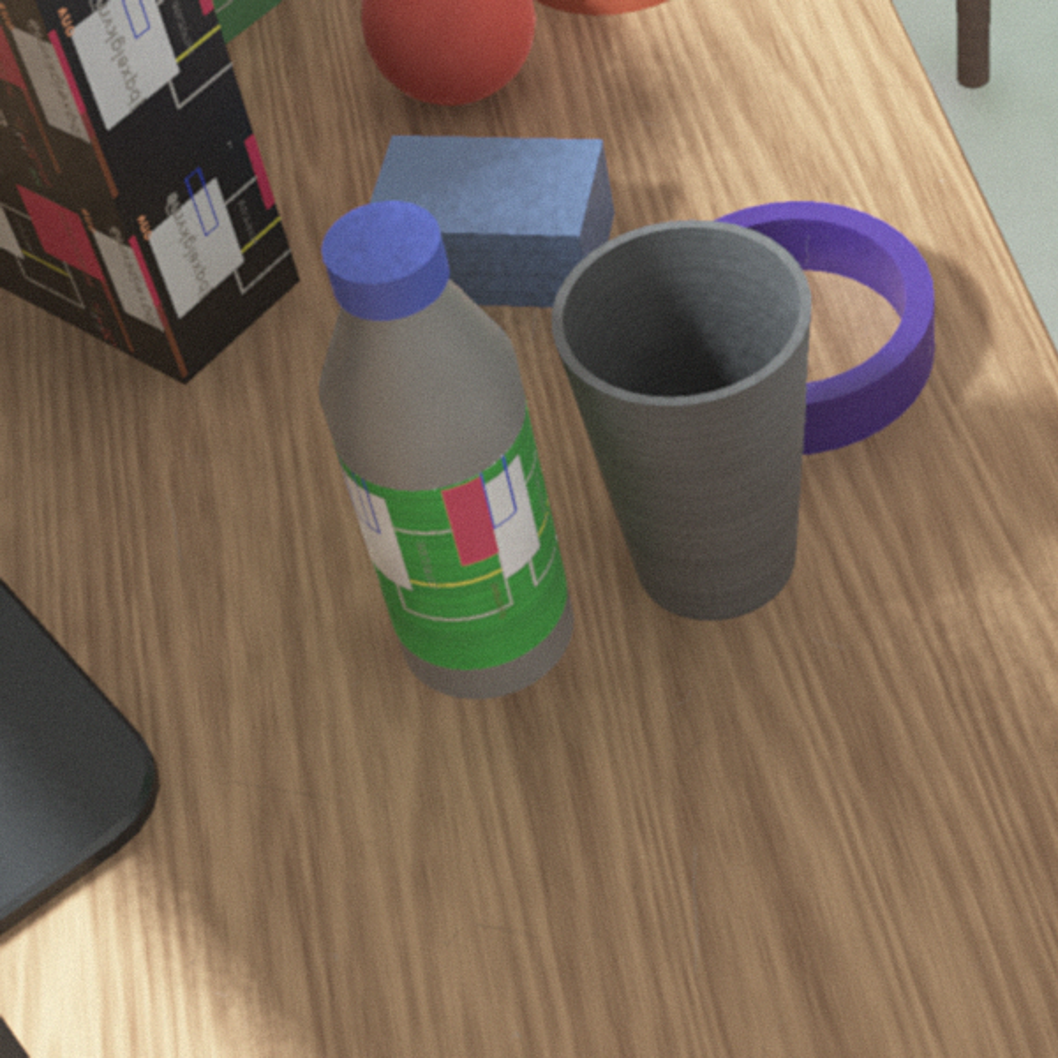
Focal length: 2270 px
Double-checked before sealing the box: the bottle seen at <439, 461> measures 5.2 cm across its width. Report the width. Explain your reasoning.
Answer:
Real size ~ 5.2 cm (your figure)
So the width is 5.2 cm.
